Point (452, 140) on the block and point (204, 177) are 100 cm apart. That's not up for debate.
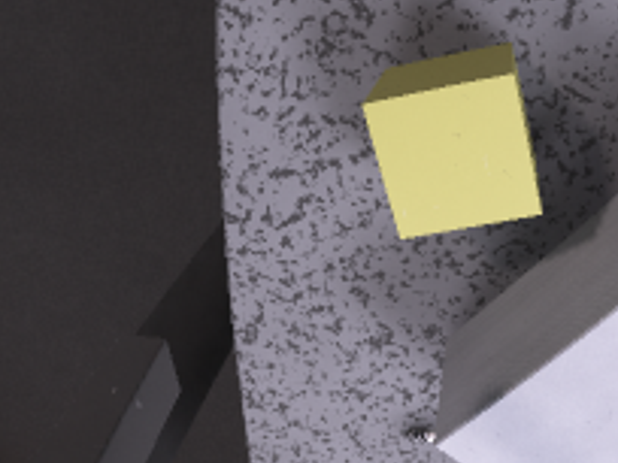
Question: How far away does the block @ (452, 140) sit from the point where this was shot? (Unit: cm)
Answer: 19.7

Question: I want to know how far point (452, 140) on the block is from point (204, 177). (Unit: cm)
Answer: 100

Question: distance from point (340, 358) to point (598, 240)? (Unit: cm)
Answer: 12.5

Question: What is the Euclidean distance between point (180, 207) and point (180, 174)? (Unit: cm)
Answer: 6.3

